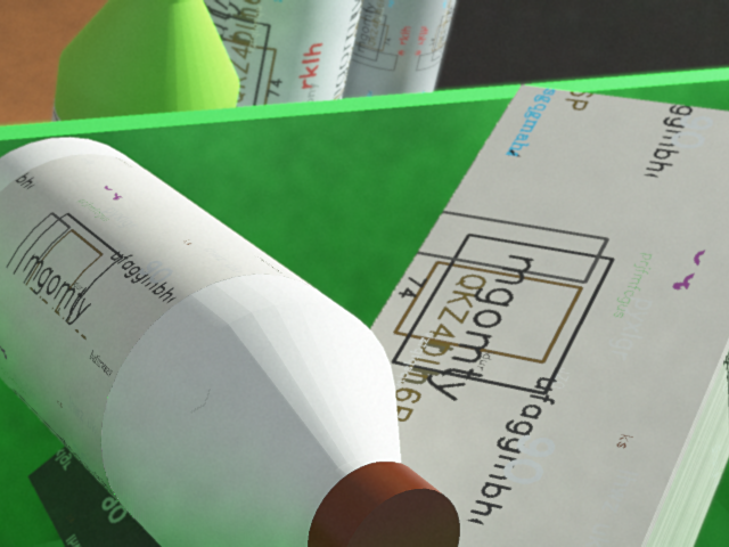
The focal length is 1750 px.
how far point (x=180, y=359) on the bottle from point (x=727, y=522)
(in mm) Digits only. 376
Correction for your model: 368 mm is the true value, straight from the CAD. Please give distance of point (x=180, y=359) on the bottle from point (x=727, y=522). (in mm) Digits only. 368
